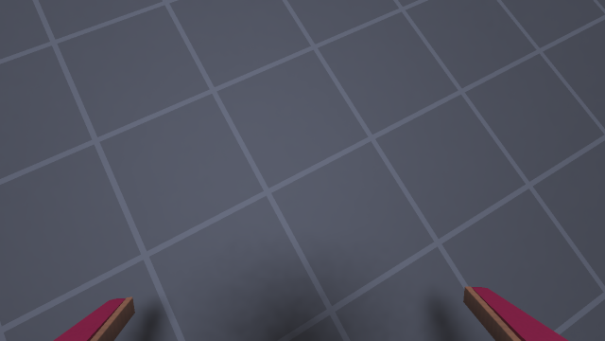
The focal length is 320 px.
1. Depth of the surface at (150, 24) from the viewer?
164 millimeters
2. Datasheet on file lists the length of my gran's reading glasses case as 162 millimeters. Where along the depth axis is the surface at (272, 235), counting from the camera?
141 millimeters
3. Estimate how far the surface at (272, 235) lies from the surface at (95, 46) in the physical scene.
127 millimeters
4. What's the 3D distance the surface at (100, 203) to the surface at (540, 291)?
198 millimeters
